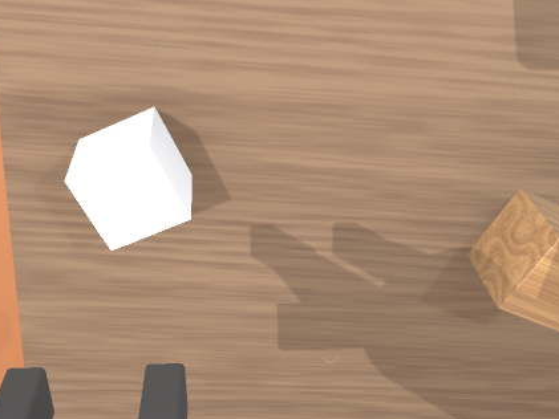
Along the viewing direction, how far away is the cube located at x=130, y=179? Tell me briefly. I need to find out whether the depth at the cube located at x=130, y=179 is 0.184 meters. Approximately 0.239 meters.
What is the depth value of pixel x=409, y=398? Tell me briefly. Somewhere near 0.364 meters.
